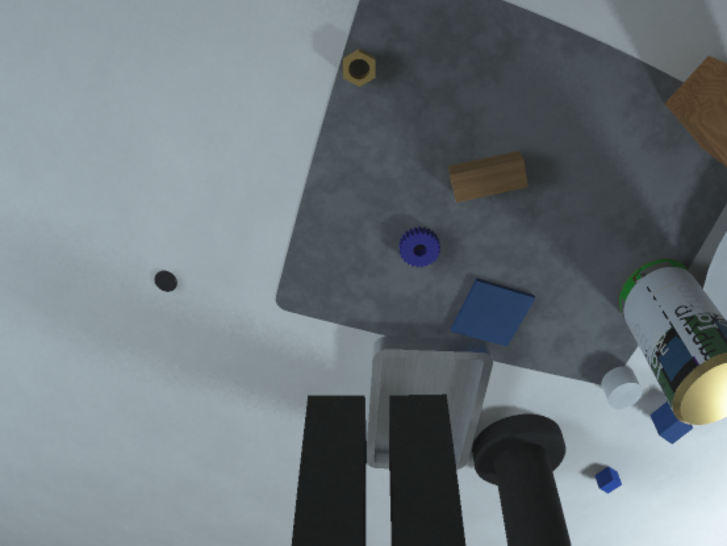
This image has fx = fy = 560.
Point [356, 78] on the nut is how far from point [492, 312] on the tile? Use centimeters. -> About 20.5 centimeters.
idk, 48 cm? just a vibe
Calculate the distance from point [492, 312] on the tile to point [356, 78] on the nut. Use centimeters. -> About 20.5 centimeters.
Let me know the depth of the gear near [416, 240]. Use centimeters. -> About 38.7 centimeters.
